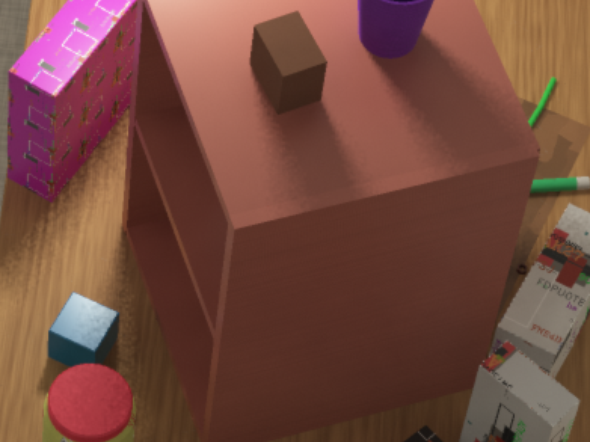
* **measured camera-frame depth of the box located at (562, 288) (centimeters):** 297
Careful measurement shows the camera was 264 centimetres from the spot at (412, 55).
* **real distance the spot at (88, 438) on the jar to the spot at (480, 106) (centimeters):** 45
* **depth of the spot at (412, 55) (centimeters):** 264
